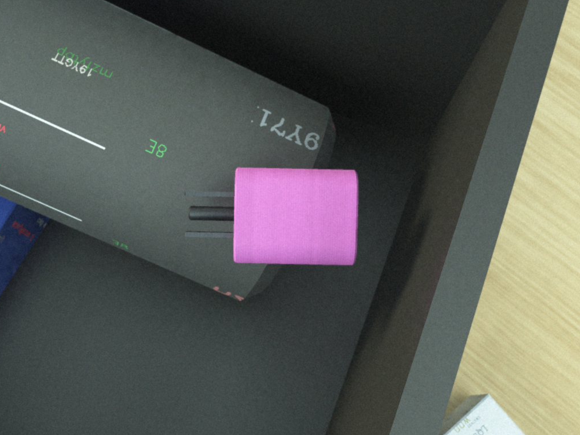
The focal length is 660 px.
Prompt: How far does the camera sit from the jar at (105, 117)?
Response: 221 millimetres.

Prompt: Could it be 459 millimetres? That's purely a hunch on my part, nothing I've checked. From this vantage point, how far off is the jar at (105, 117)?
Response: 221 millimetres.

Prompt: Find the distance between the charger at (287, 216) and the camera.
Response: 196 millimetres.

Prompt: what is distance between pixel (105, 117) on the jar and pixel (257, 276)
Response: 78 millimetres.

